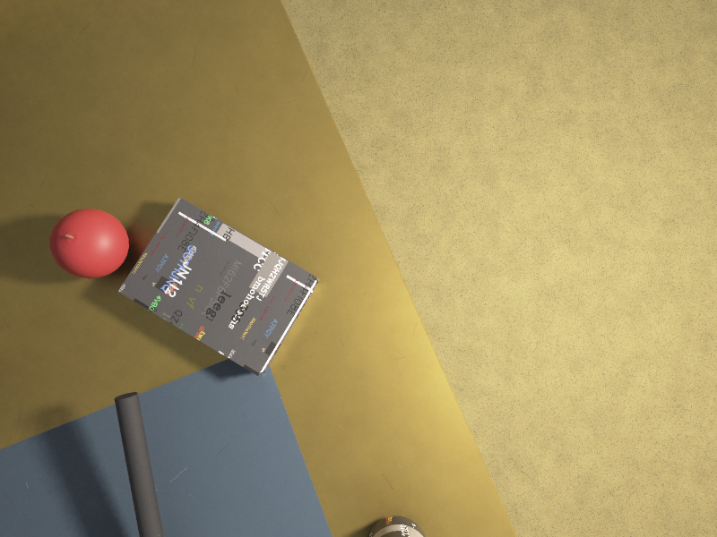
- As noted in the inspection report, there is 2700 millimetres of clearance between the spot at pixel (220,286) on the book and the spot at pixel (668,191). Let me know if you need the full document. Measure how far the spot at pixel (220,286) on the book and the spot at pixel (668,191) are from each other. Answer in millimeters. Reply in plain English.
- The Euclidean distance from the spot at pixel (220,286) on the book to the spot at pixel (668,191) measures 2700 millimetres.
